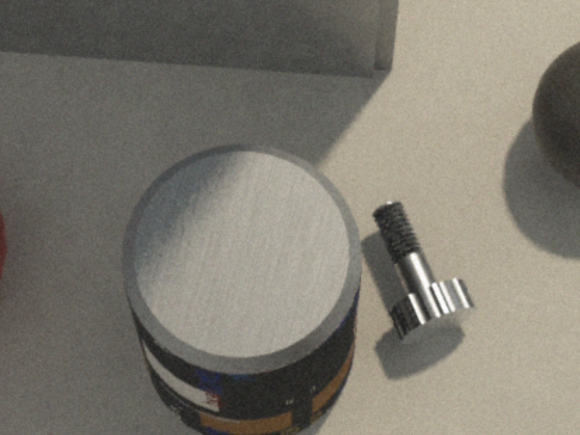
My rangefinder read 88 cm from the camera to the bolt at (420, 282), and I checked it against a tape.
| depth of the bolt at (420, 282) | 88 cm |
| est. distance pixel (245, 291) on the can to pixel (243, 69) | 18 cm |
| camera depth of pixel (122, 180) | 92 cm |
